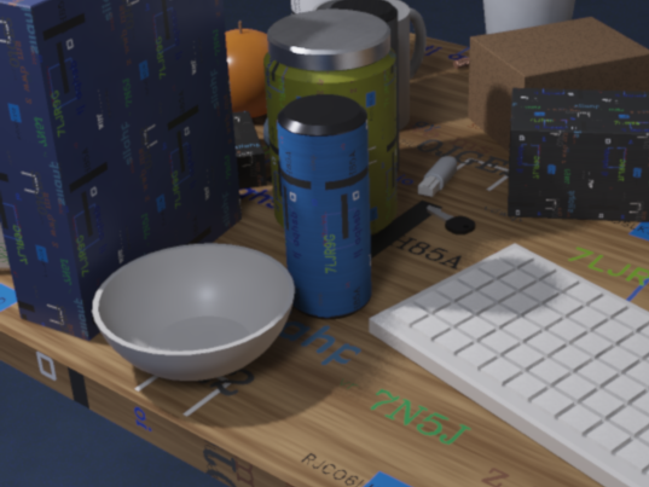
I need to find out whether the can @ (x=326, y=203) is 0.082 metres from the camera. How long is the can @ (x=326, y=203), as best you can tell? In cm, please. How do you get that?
Distance from the camera ≈ 68.6 cm
Opposite edges: (320, 94), (331, 319)
Apparent size = sqrt((331 - 320)^2 + (319 - 94)^2) = 225 px
Focal length ≈ 1130 px
Actual size = distance from the camera * apparent size / focal length = 68.6 * 225 / 1130 = 13.7 cm
